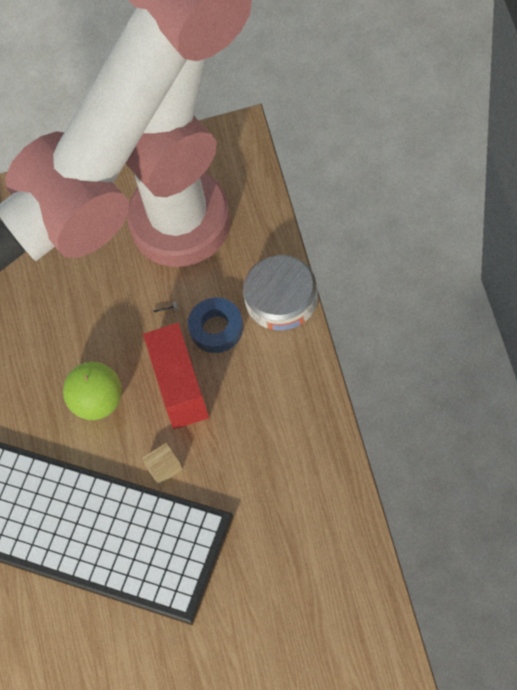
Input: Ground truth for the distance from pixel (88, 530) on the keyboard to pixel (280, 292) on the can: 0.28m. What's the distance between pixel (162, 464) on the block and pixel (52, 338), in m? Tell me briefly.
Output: Straight line: 0.18m.
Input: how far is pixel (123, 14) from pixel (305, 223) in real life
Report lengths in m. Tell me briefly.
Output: Straight line: 0.44m.
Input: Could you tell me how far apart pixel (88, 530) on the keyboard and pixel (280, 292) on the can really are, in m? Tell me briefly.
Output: You said it's 0.28m.
